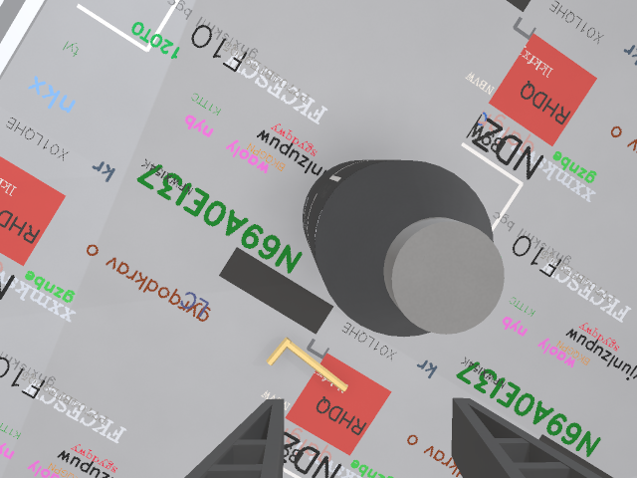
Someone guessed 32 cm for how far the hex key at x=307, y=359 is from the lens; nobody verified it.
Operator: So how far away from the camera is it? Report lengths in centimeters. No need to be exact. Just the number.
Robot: 35
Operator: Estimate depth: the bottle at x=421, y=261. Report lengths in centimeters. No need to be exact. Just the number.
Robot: 17
